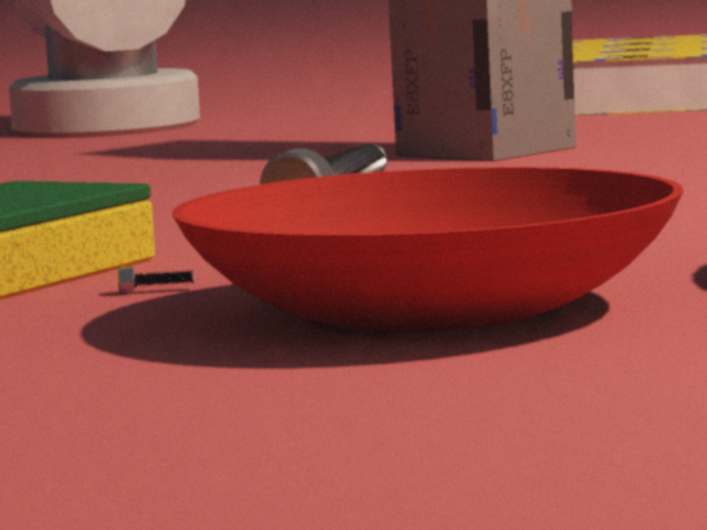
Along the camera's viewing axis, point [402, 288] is 657 millimetres out.
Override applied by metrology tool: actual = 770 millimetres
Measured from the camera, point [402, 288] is 770 millimetres away.
